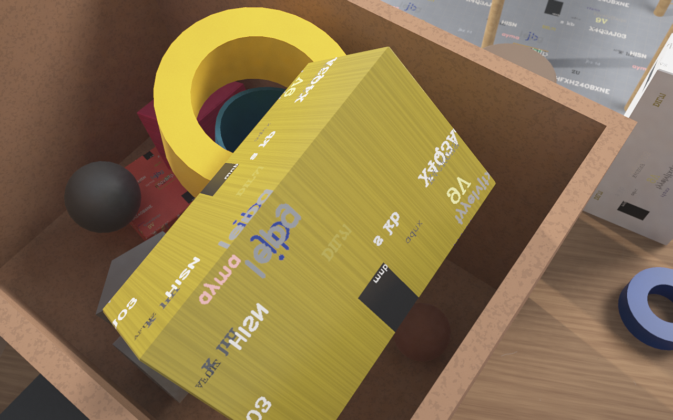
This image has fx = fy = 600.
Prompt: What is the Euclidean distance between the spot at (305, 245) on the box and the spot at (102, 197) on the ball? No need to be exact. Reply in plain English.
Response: Roughly 26 centimetres in a straight line.

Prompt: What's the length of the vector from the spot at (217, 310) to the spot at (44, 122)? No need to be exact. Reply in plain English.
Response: 32 centimetres or so.

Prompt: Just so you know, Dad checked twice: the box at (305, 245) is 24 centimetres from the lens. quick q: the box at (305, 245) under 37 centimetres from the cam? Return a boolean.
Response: true

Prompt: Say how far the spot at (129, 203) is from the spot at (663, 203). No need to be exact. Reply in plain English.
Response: I get 41 centimetres.

